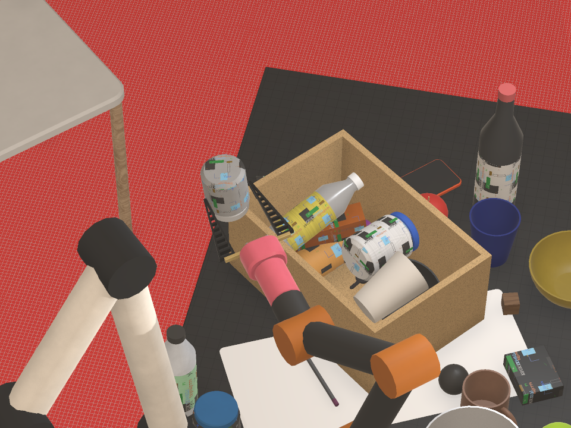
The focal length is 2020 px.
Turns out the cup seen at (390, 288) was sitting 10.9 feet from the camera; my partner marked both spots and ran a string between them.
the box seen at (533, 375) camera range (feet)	11.1
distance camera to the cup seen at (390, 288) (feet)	10.9
